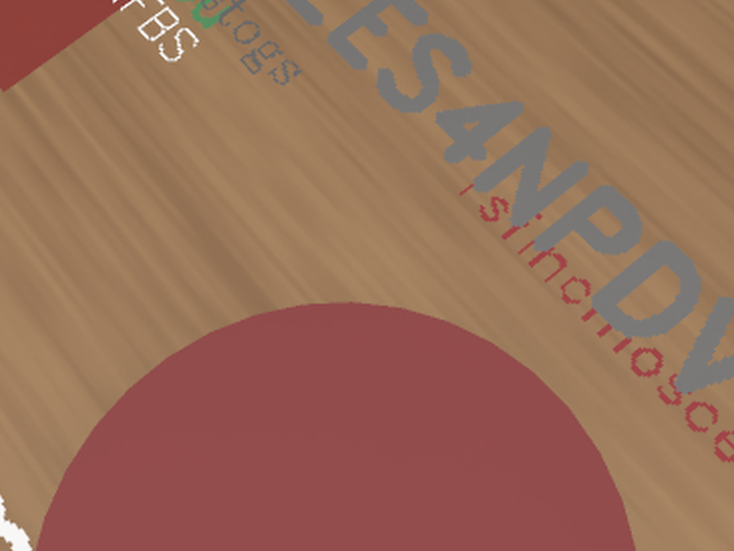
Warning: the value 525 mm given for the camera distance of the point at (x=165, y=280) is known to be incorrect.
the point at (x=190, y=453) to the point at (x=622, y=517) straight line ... 74 mm
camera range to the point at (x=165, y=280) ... 215 mm
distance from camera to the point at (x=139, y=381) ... 203 mm
